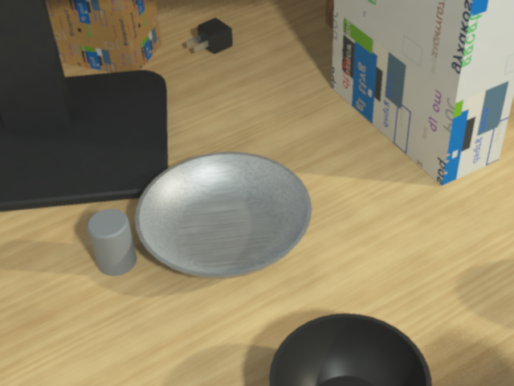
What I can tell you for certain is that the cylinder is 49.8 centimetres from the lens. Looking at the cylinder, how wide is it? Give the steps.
Depth = 49.8 cm (from the question)
Edges: (92, 247), (132, 237)
Size in the image = √((132 - 92)² + (247 - 237)²) = 41 px
Focal length ≈ 770 px
True size = depth · size in the image / focal length = 49.8 · 41 / 770 = 2.7 cm
